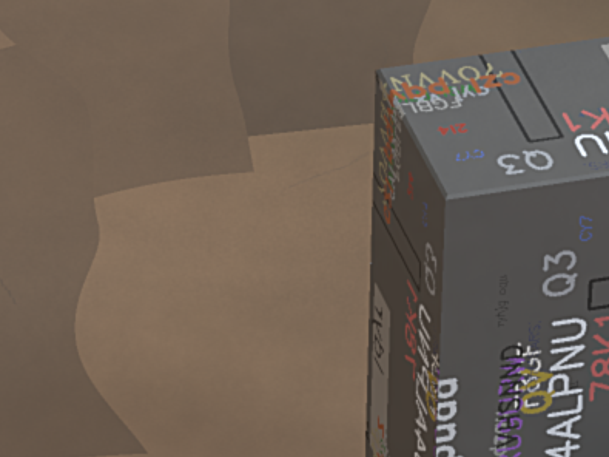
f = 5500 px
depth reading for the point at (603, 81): 1.3 m.
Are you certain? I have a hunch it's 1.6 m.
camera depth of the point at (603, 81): 1.3 m.
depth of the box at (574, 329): 1.3 m.
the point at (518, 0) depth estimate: 1.6 m.
